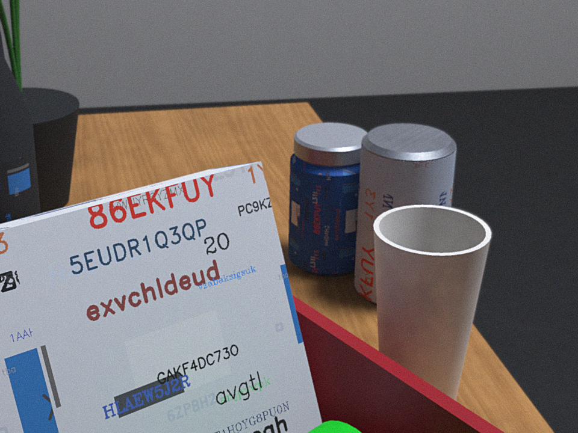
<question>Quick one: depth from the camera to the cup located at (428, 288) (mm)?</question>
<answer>593</answer>
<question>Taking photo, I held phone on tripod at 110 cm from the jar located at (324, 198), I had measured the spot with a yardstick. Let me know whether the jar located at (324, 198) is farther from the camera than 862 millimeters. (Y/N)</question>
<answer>Y.</answer>
